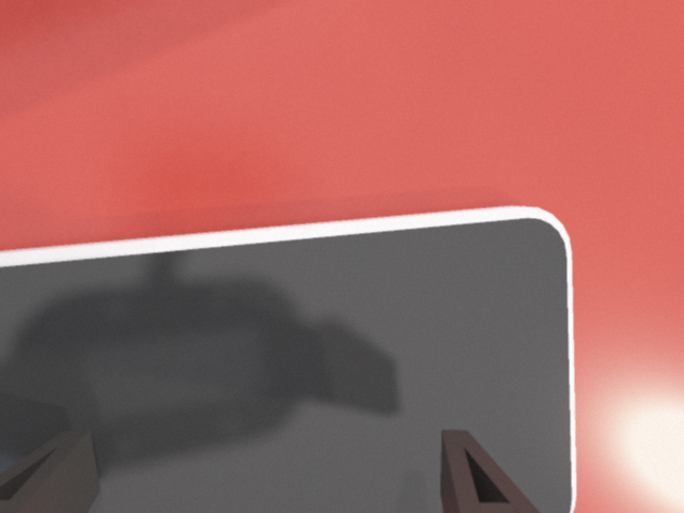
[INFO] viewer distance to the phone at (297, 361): 11.1 cm
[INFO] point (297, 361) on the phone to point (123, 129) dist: 5.2 cm
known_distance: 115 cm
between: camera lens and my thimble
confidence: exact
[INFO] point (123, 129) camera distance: 10.8 cm
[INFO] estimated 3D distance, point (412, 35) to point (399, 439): 7.8 cm
